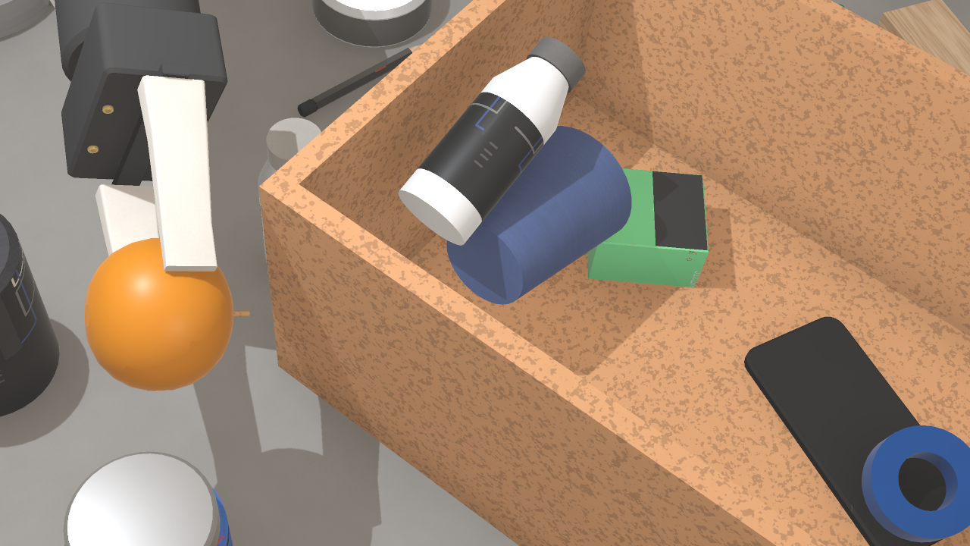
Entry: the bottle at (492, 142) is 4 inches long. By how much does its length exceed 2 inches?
2 inches.
